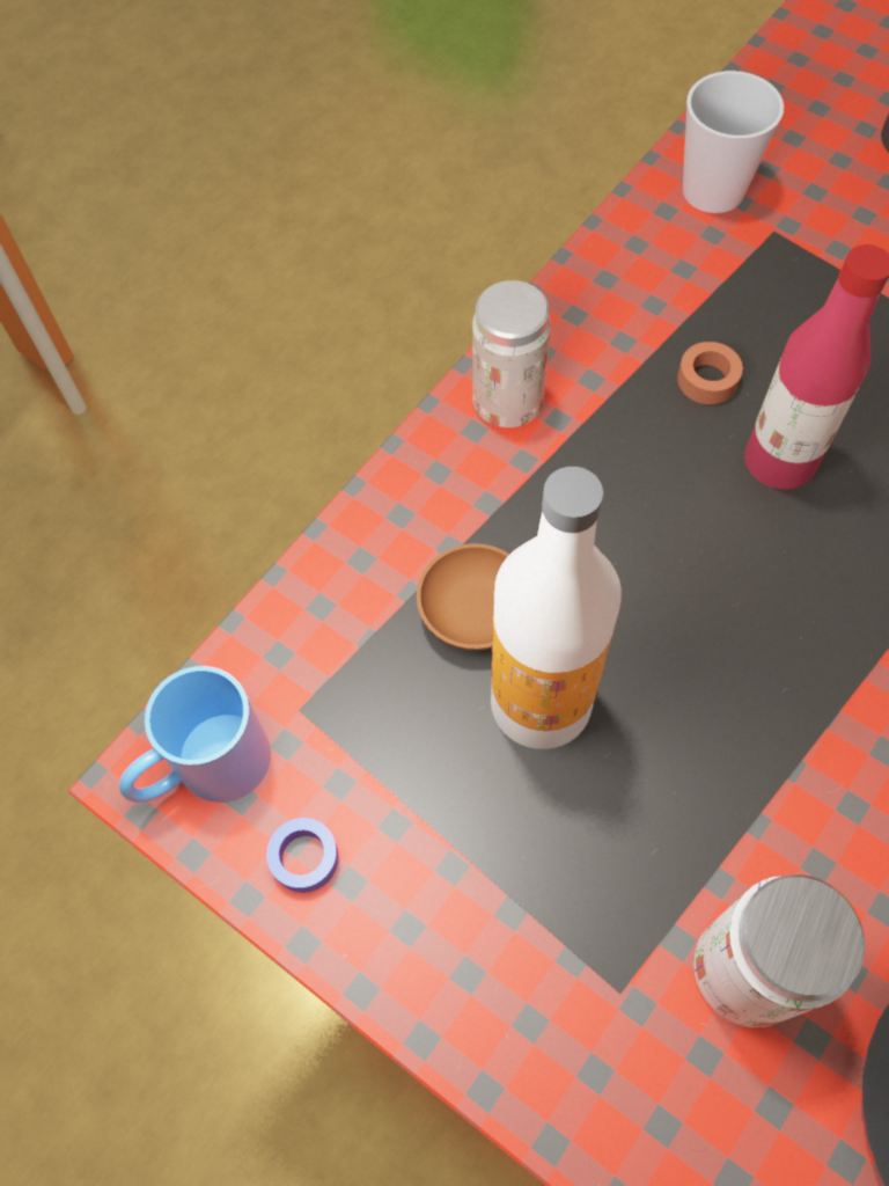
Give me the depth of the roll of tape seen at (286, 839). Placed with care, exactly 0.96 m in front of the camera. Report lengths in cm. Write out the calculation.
Distance from the camera = 96.0 cm, as given
No estimate is needed, so the answer is 96.0 cm.
